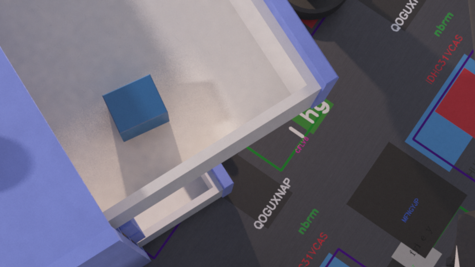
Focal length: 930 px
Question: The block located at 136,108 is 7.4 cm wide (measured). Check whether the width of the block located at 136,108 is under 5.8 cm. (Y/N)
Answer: N.

